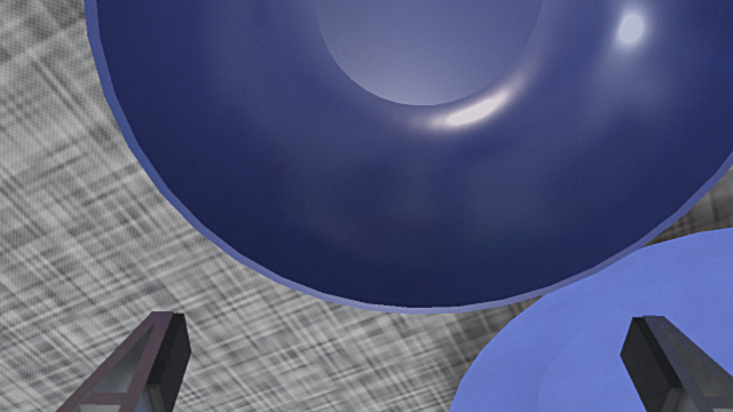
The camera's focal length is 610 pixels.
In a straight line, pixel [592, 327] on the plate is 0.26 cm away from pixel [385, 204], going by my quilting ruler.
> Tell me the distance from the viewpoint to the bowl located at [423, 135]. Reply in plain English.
Roughly 22.6 cm from the viewpoint.
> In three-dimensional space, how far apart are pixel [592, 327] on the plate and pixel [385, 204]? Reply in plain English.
0.26 cm can't be right. It looks like about 13.2 cm.
